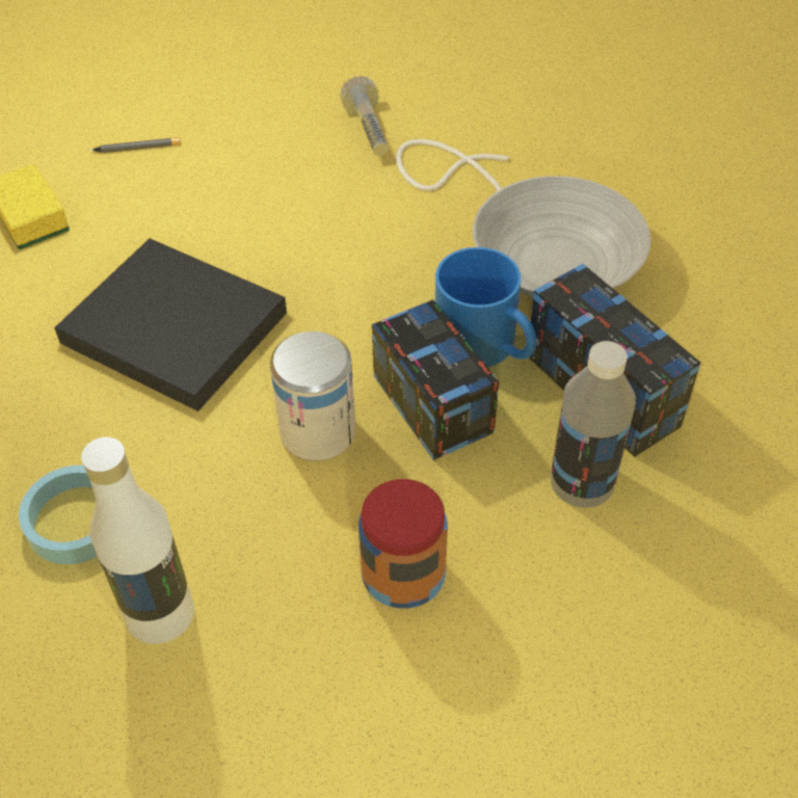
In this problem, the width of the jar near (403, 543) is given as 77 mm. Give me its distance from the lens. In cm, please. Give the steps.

Physical size = 7.7 cm (as stated)
Opposite edges: (360, 543), (446, 543)
Apparent size = 446 − 360 = 86 px
Focal length ≈ 1120 px
Depth = focal length × physical size ÷ apparent size = 1120 × 7.7 ÷ 86 = 100.3 cm
